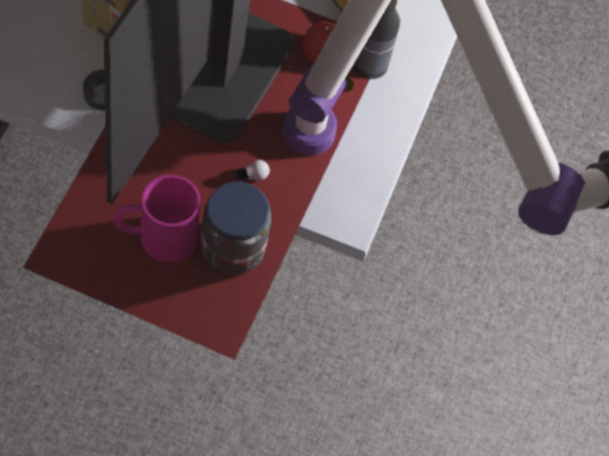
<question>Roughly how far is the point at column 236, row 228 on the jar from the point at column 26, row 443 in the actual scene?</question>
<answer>They're about 2.9 feet apart.</answer>
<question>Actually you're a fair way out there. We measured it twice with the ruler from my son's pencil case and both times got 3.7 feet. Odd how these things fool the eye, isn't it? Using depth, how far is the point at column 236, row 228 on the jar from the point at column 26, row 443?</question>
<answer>It's 3.7 feet, as stated.</answer>
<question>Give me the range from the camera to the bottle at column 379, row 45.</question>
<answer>That's 9 feet.</answer>
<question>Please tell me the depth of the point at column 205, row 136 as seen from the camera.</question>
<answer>9 feet from the camera.</answer>
